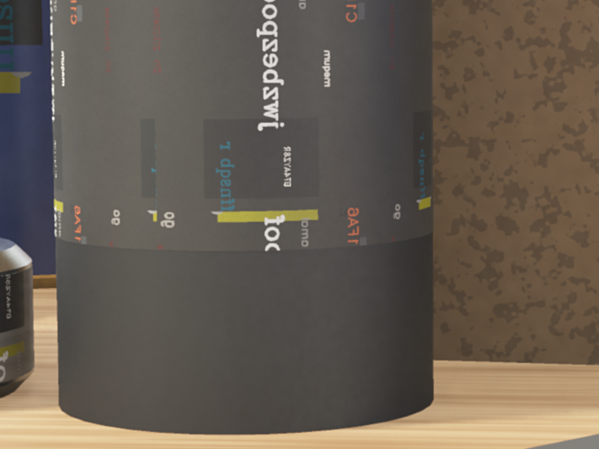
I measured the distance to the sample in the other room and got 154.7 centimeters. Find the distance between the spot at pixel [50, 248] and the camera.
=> about 73.3 centimeters
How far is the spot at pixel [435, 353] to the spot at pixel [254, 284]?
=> about 11.4 centimeters
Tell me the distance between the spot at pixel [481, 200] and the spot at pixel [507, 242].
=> about 1.3 centimeters
